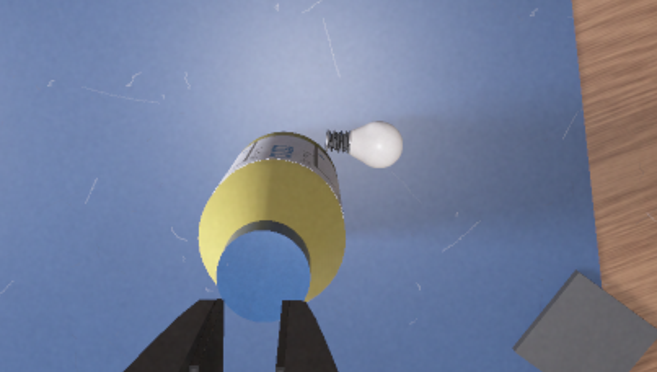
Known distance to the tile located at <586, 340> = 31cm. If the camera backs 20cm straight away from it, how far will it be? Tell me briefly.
That comes to 51cm.
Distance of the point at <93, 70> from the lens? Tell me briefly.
The depth is 28.7cm.
